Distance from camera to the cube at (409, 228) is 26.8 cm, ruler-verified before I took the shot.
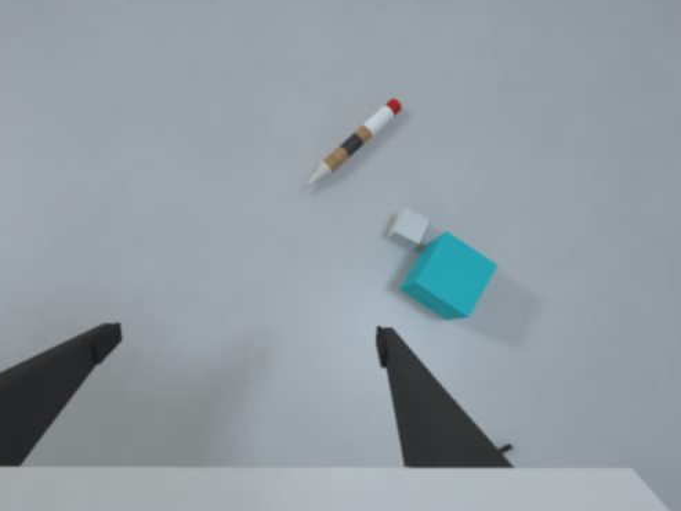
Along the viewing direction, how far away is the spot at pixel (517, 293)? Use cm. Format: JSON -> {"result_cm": 28.8}
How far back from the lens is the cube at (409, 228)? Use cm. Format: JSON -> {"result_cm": 26.8}
